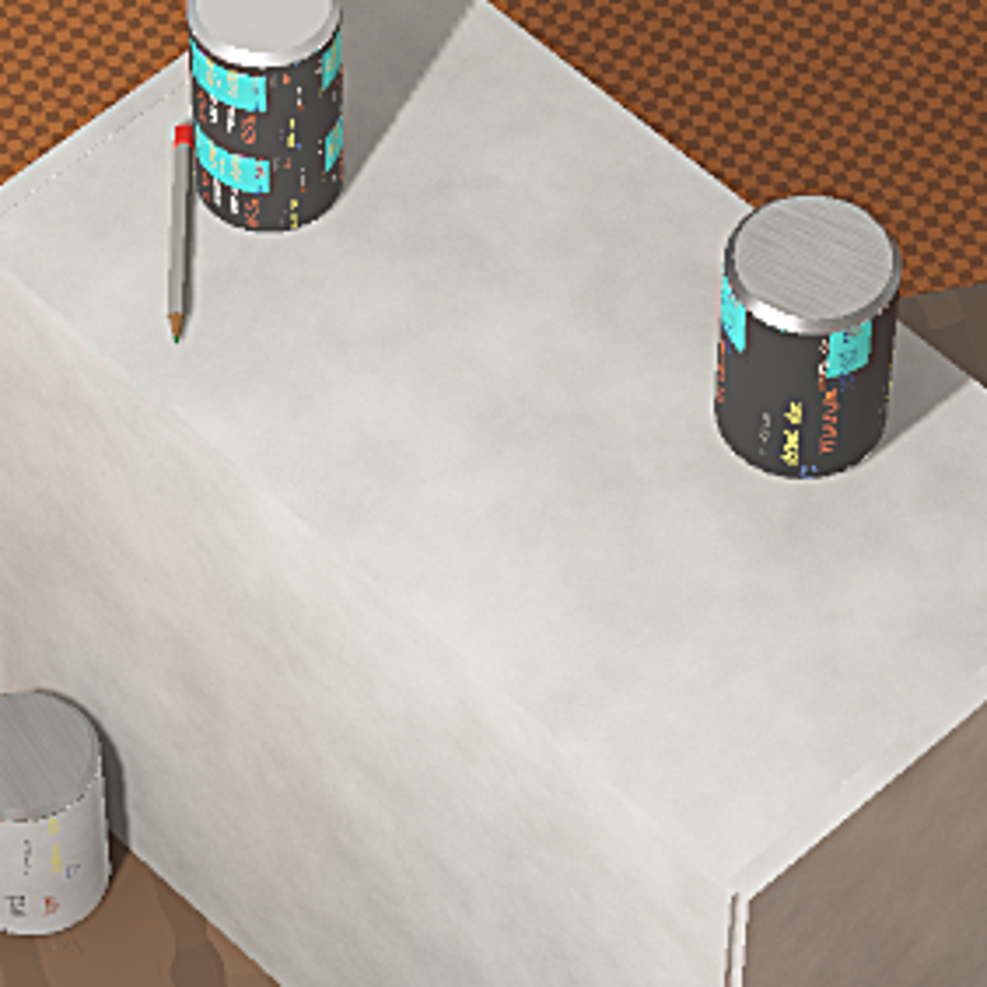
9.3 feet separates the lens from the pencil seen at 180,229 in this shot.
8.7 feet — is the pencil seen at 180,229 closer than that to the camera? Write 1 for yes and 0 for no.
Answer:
0
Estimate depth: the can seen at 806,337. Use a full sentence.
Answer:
Relative to the camera, the can seen at 806,337 sits at a depth of 8.7 feet.
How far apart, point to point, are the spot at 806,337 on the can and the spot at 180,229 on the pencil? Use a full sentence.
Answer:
The segment joining the spot at 806,337 on the can and the spot at 180,229 on the pencil has a length of 1.1 feet.
